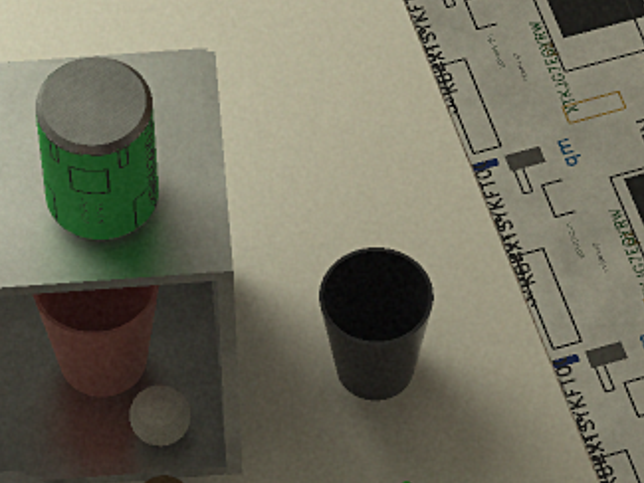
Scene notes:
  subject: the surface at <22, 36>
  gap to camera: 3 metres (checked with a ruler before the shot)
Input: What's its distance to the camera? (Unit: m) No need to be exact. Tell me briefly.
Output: That's 3 metres.
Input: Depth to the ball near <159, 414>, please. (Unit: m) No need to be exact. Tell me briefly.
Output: That's 2.8 metres.
